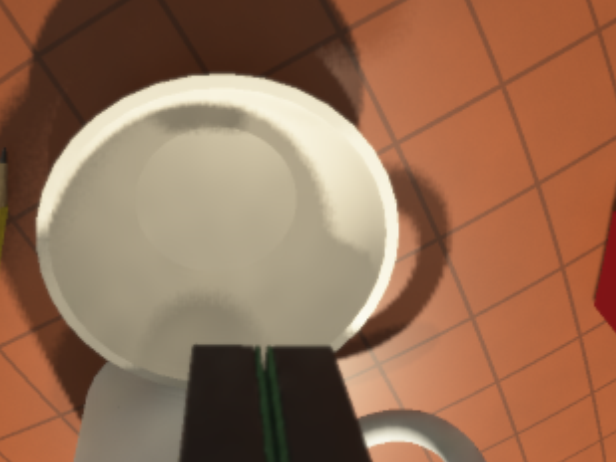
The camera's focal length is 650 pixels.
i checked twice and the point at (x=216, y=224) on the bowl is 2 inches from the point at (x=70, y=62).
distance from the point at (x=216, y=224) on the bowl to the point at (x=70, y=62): 2 inches
